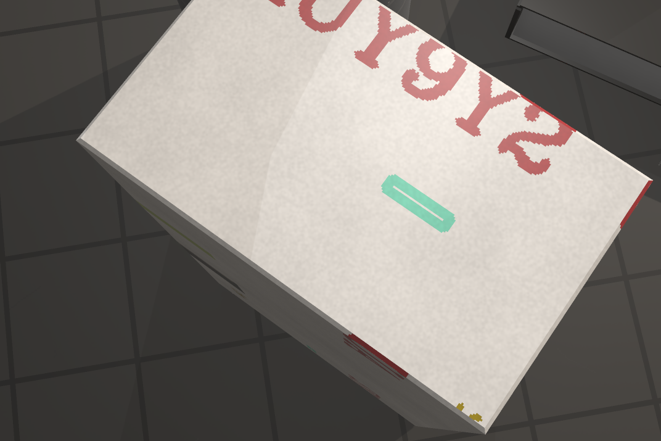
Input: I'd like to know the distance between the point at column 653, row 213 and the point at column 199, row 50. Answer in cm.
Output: 22.9 centimetres.
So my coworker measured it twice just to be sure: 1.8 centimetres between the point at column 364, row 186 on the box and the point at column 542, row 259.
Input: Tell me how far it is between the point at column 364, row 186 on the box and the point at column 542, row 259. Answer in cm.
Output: 1.8 centimetres.
